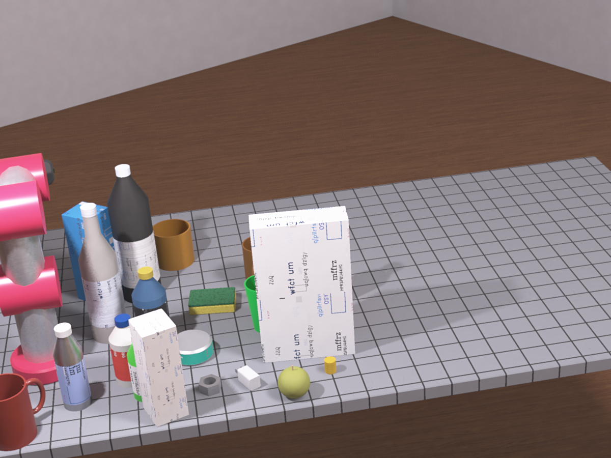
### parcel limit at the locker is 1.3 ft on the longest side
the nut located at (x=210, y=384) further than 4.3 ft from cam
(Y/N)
Y.

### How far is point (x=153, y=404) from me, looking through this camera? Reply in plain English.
Along the camera's viewing axis, point (x=153, y=404) is 6.1 ft out.

